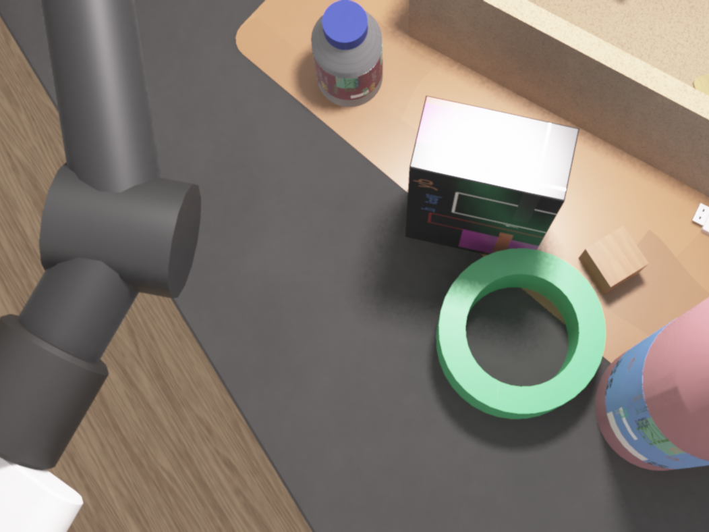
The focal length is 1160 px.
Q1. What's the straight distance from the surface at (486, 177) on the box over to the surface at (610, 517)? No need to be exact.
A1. ~11 in

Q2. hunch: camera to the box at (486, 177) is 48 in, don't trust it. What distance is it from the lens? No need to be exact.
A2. ~26 in

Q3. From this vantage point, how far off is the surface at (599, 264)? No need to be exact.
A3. ~31 in

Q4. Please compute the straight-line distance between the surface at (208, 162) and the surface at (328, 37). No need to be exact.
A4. ~6 in

